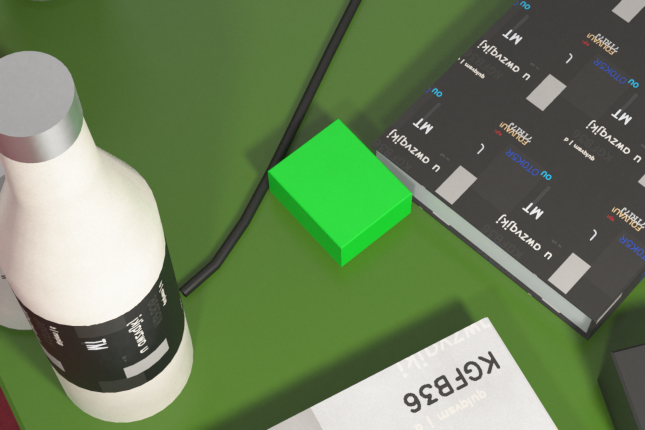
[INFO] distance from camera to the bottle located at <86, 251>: 0.51m.
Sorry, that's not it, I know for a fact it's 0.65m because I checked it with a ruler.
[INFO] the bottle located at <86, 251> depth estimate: 0.65m.
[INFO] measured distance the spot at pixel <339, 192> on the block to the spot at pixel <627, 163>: 0.17m.
